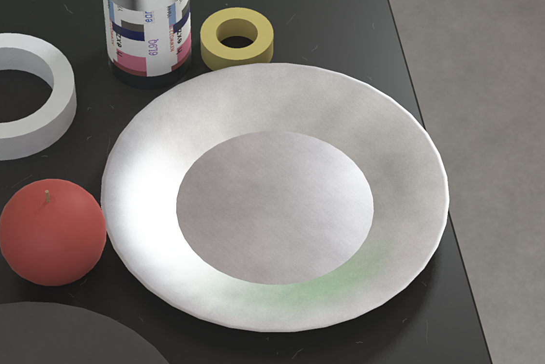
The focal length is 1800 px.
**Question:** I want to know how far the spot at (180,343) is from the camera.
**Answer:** 1204 mm.

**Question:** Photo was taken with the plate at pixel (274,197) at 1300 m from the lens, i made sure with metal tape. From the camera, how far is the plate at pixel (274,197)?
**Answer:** I think there's been a mix-up: it looks like 1281 mm, not 1300 m.

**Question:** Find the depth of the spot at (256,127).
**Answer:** 1322 mm.

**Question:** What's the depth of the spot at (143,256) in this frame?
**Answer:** 1230 mm.

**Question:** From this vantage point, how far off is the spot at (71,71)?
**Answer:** 1330 mm.

